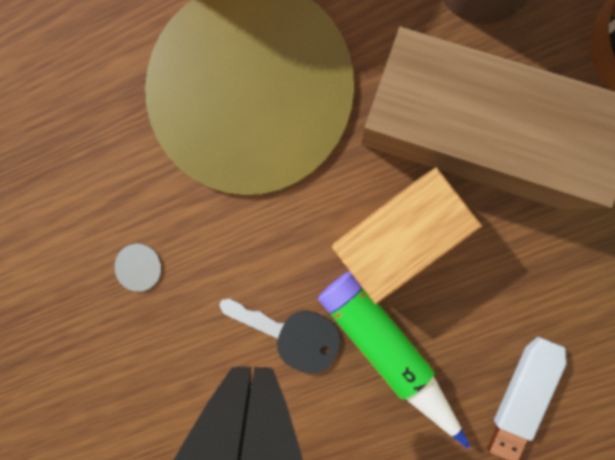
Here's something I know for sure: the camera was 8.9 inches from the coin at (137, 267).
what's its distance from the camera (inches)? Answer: 8.9 inches
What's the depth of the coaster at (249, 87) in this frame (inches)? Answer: About 8.6 inches
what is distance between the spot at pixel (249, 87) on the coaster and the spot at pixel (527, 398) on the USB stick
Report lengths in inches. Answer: About 6.9 inches
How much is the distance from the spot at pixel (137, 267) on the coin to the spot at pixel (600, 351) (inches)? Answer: About 8 inches
